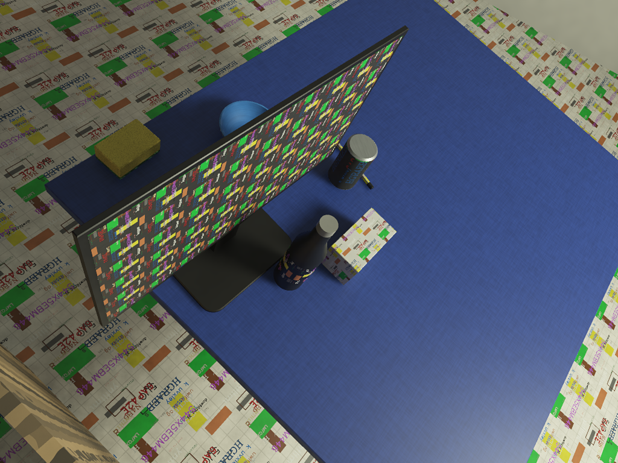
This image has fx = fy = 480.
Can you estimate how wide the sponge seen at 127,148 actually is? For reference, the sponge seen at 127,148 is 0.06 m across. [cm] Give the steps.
Real size = 6.0 cm (as stated)
So the width is 6.0 cm.
